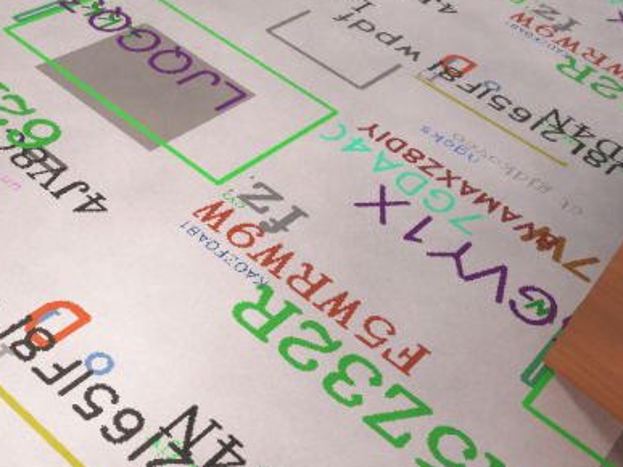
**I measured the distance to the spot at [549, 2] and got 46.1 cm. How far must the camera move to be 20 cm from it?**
26.1 cm

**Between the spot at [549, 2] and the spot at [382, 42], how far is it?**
11.6 cm

